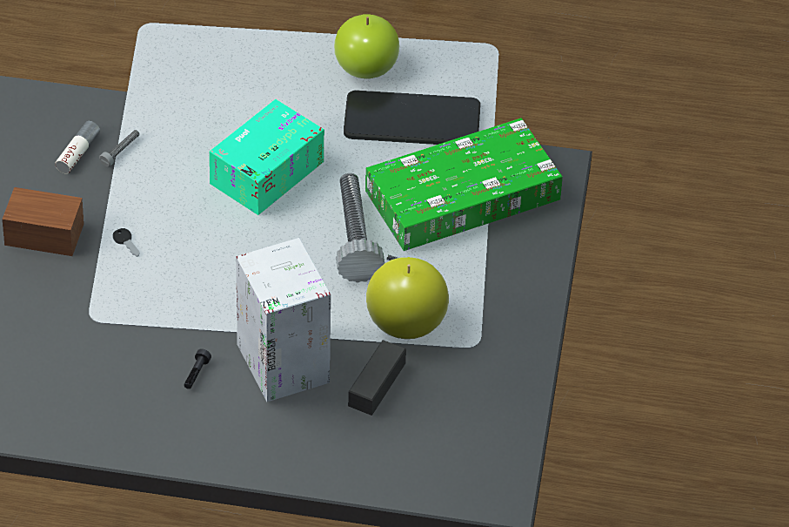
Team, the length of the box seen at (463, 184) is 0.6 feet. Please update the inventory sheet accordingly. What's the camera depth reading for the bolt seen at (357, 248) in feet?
10.1 feet

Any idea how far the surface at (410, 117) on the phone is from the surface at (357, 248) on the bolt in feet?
0.8 feet

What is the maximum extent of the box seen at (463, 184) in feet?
0.6 feet

